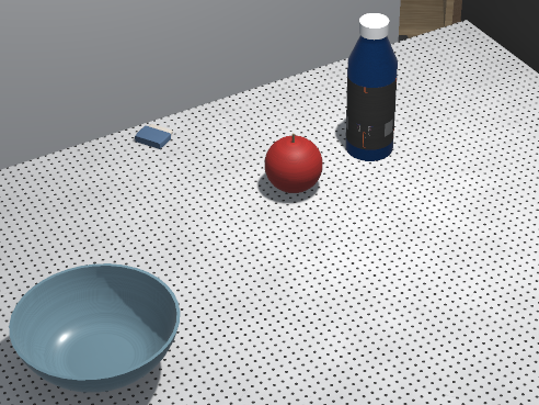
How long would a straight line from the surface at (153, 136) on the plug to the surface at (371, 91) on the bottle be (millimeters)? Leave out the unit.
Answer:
249
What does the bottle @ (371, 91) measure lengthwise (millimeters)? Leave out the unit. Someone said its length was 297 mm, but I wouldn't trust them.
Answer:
159
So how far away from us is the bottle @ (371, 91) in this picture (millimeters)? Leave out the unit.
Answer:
1296
